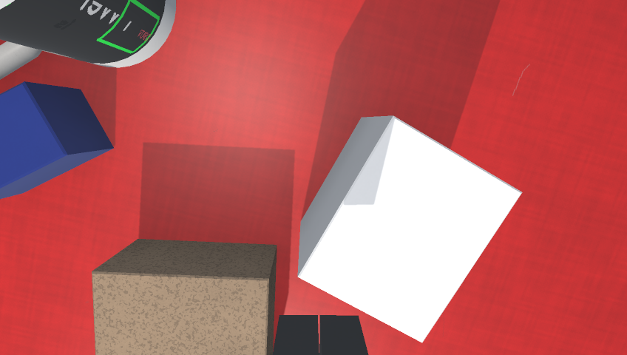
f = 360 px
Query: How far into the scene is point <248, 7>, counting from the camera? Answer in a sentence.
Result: Its depth is about 0.196 meters.
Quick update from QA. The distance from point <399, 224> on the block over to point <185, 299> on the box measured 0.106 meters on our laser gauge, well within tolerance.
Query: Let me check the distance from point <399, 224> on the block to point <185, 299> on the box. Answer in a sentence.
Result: That's given as 0.106 meters.
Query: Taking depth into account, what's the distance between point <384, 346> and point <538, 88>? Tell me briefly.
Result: Straight line: 0.179 meters.
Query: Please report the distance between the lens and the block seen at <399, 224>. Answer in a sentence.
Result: It's 0.136 meters away.
